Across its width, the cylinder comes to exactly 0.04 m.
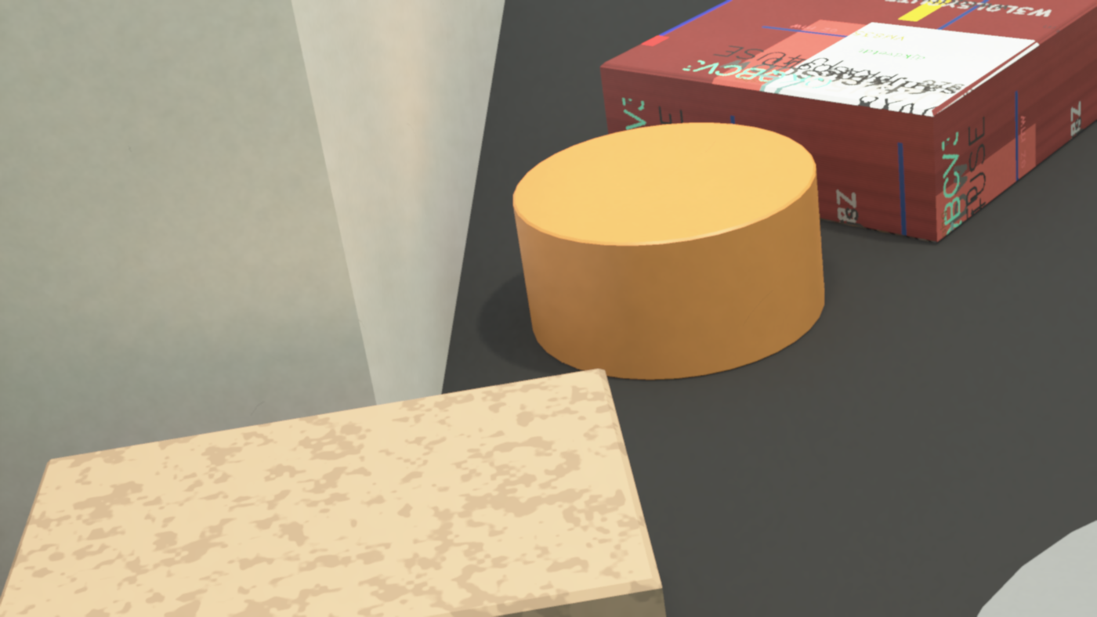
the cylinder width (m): 0.04
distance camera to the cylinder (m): 0.21
